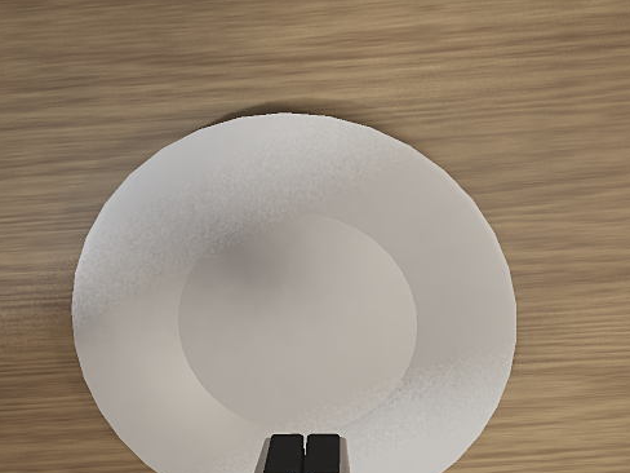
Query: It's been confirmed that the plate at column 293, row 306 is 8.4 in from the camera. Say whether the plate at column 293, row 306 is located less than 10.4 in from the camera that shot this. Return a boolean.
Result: True
